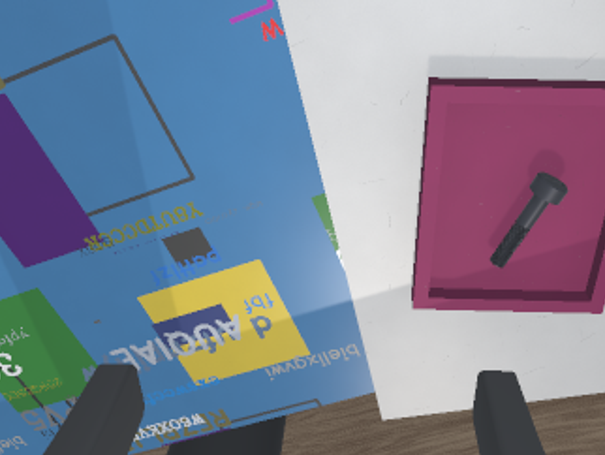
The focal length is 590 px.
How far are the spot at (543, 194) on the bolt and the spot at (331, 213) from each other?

Close to 9.7 cm.

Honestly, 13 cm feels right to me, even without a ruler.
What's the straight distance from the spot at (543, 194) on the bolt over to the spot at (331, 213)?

The distance is about 9.7 cm.

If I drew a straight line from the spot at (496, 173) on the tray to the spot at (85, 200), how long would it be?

About 19.5 cm apart.

